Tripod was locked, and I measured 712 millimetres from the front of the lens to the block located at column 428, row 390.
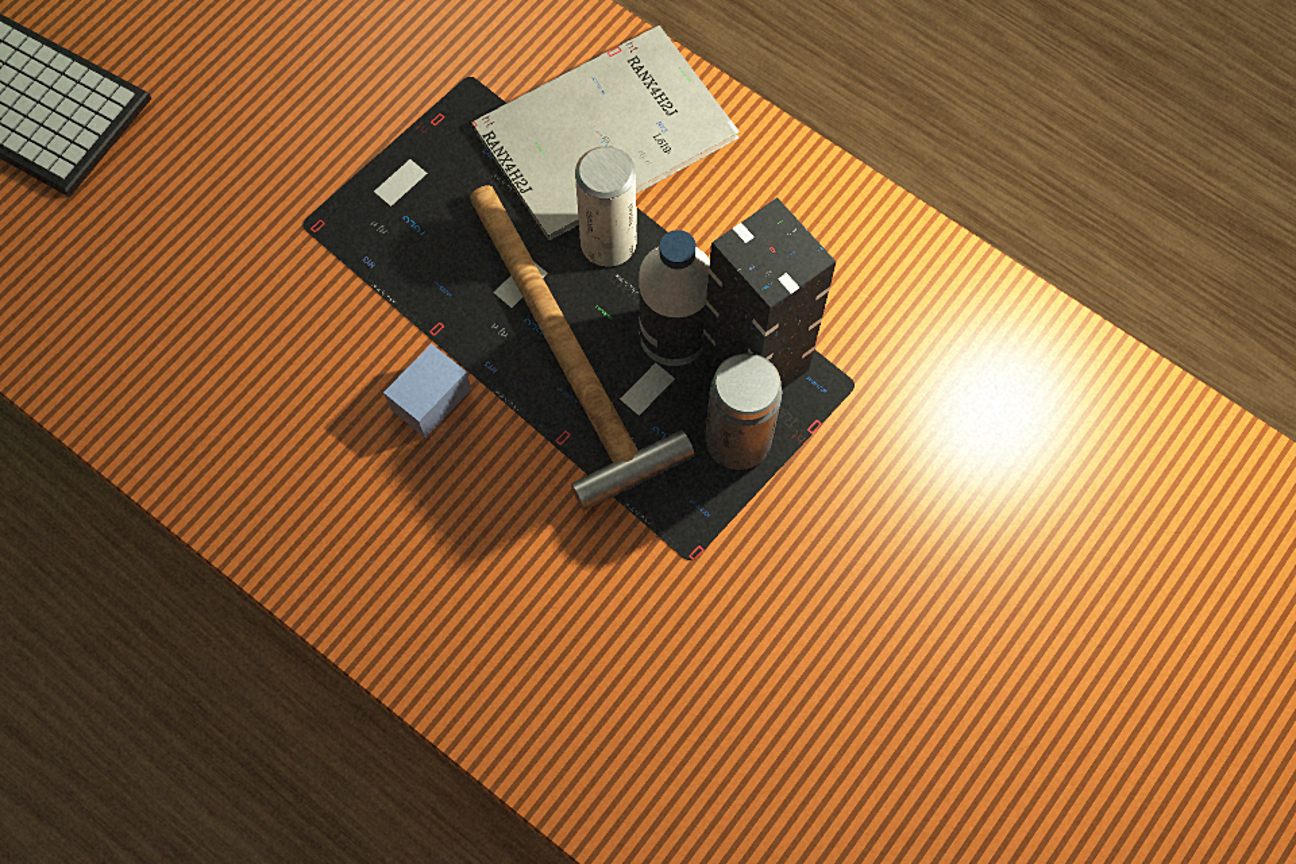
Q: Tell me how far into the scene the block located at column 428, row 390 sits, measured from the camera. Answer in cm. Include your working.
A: Distance ≈ 71.2 cm (your figure)
There's nothing to calculate: the depth is 71.2 cm.
